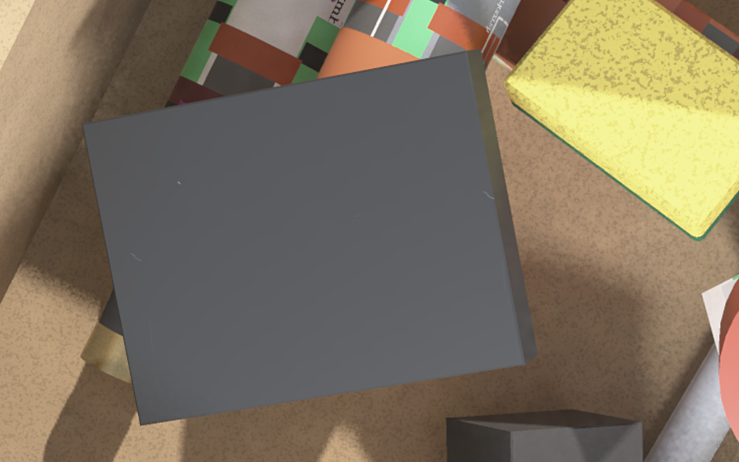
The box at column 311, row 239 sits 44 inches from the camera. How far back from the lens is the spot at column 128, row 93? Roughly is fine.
approx. 52 inches

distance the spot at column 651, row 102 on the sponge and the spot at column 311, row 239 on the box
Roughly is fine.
approx. 7 inches

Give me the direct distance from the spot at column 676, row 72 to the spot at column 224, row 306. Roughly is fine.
approx. 9 inches

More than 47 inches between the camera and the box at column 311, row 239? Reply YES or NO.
NO

